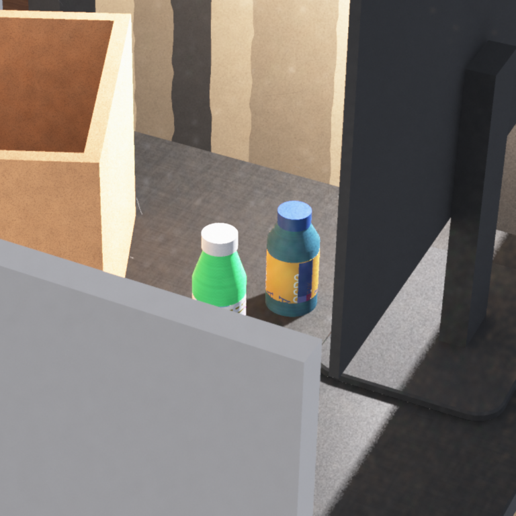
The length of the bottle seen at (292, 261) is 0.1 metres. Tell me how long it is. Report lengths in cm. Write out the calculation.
Actual span ≈ 10.0 cm (as stated)
There's nothing to calculate: the length is 10.0 cm.
